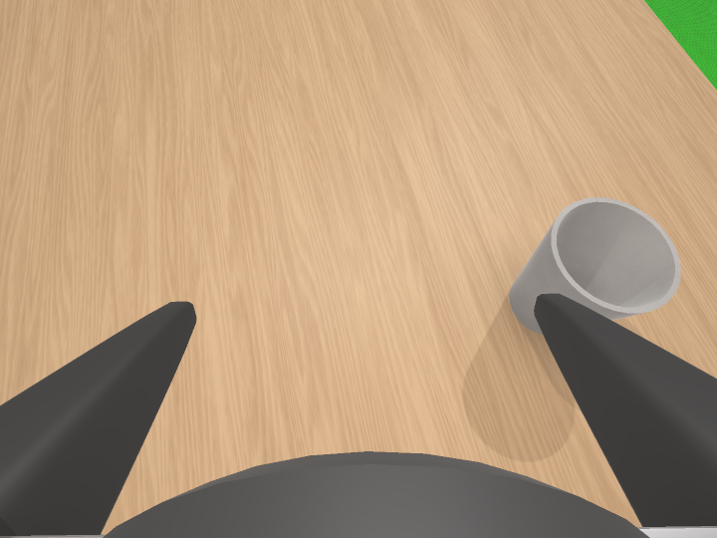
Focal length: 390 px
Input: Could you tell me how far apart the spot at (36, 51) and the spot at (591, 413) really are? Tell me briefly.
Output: About 50.3 centimetres apart.
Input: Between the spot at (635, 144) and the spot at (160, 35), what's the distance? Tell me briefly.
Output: Close to 45.2 centimetres.
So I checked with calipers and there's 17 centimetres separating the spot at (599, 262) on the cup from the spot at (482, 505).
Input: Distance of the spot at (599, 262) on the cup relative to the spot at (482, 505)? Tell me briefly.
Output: 17 centimetres, going by the figure you gave.
